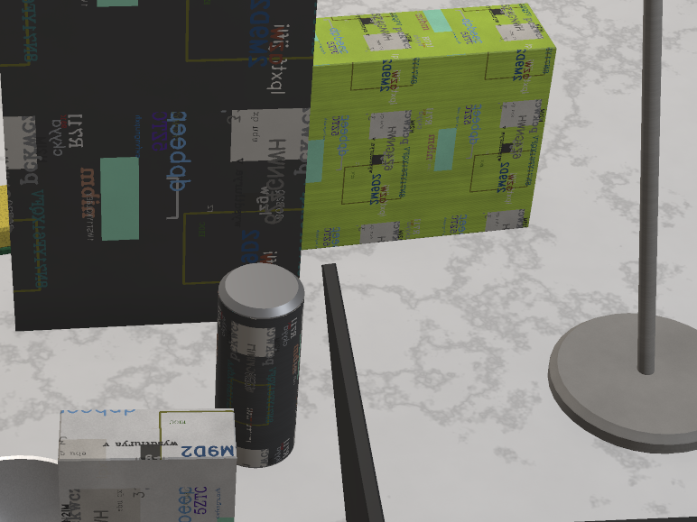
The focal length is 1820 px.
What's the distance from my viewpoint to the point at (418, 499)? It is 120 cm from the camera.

120 cm

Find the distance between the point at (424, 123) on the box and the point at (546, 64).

10.1 cm

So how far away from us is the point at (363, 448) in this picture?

90.4 cm

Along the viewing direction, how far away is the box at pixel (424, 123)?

135.9 cm

